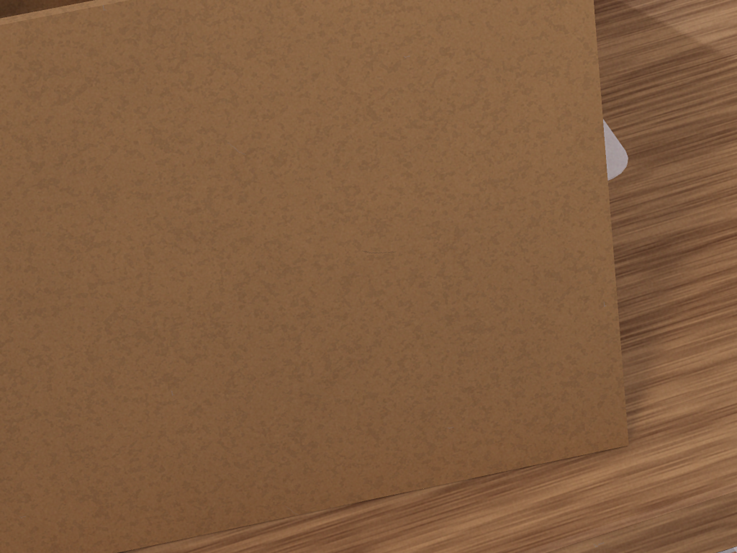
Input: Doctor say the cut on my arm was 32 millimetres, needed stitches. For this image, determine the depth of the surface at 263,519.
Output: roughly 1174 millimetres
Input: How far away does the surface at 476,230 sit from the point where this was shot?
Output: roughly 1123 millimetres
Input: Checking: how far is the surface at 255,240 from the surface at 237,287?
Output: roughly 19 millimetres
